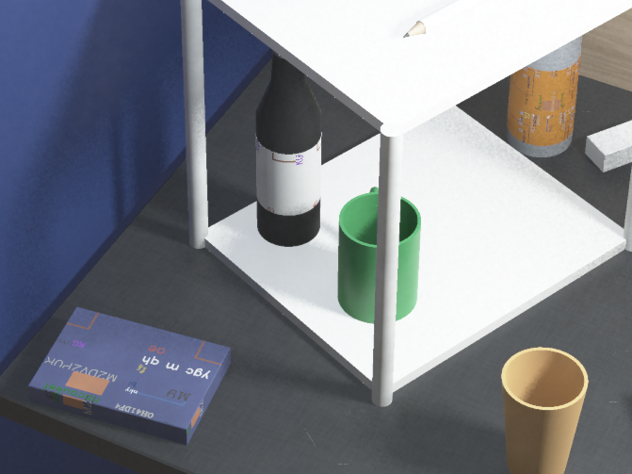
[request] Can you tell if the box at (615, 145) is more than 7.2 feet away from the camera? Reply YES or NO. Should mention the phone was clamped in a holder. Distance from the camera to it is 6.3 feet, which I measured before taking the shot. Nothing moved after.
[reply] NO
